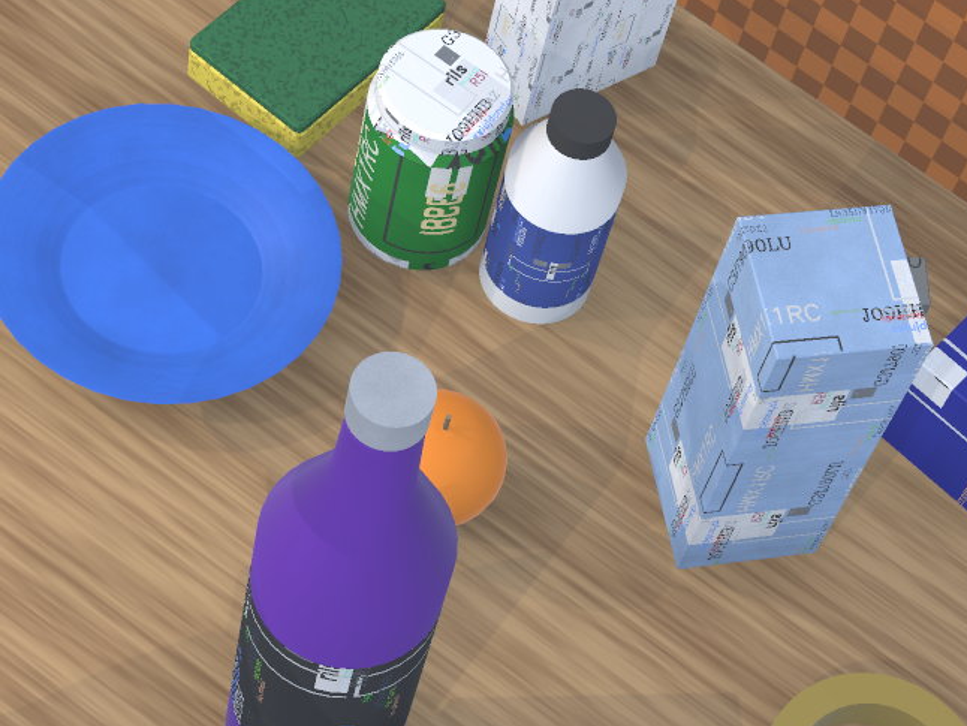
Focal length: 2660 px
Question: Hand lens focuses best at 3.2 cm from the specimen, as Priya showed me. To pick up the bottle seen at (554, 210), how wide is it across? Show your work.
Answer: Distance: about 122.7 cm
Endpoints: (500, 186), (610, 223)
Size in pixels = sqrt((610 - 500)^2 + (223 - 186)^2) = 116 px
Real size = distance * size in pixels / focal length = 122.7 * 116 / 2660 = 5.4 cm
